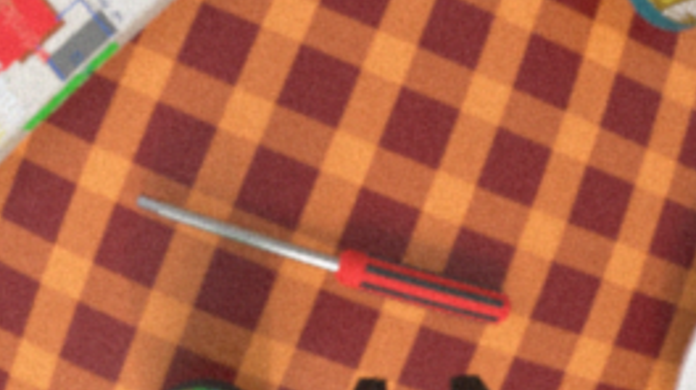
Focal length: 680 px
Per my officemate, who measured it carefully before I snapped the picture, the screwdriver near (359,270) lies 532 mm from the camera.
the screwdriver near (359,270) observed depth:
532 mm.
